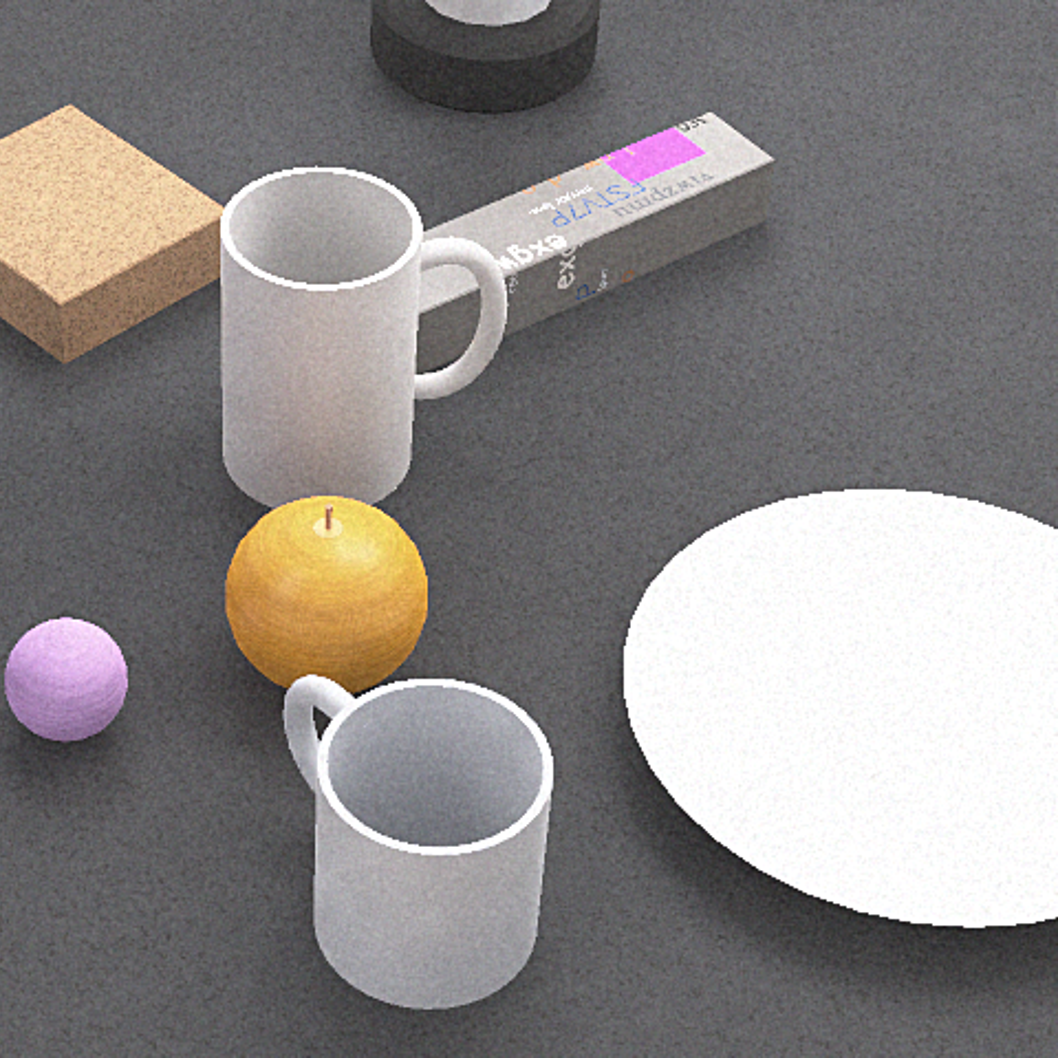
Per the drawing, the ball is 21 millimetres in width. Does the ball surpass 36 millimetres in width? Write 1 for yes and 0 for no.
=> 0
